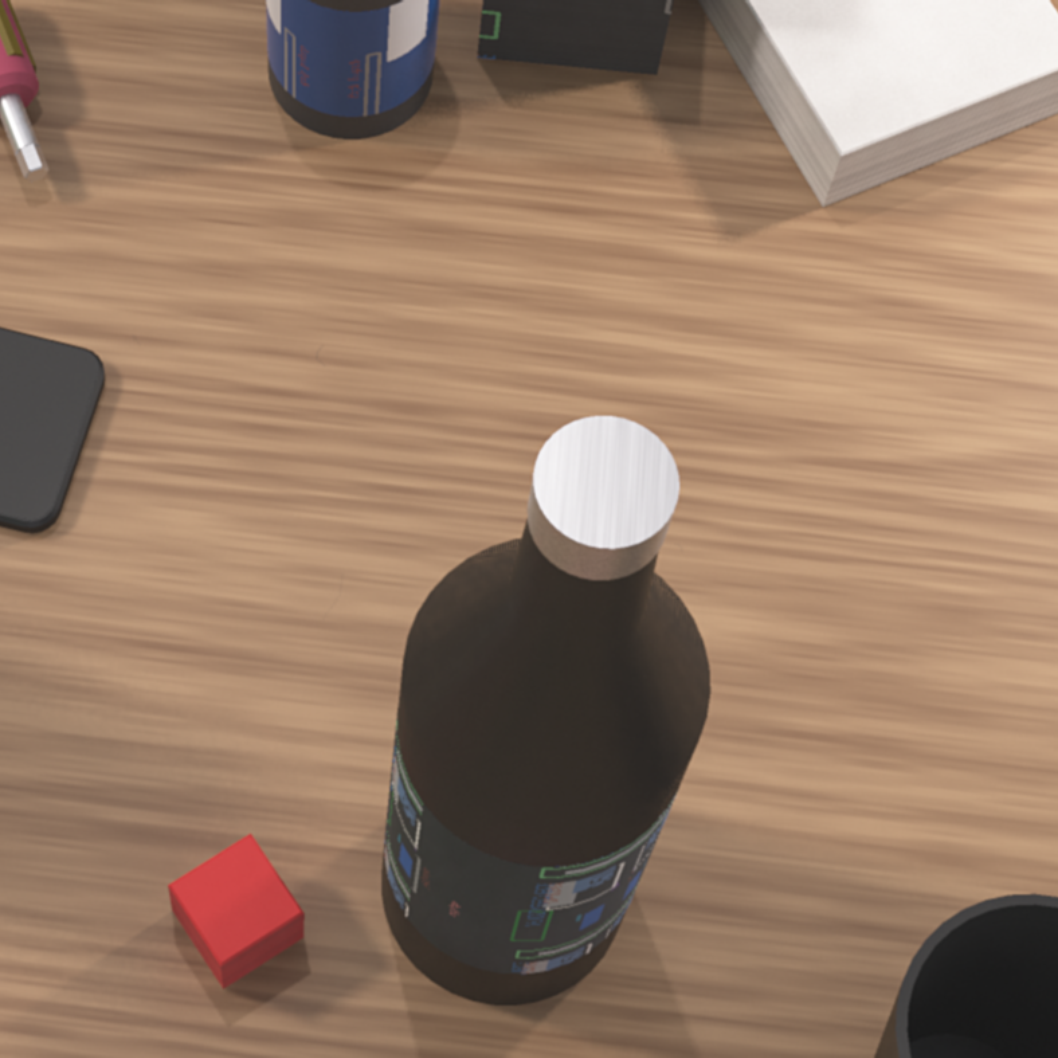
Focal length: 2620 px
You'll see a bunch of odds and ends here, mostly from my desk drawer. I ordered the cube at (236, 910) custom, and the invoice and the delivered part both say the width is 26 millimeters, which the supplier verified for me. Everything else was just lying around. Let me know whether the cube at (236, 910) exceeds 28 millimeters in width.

no

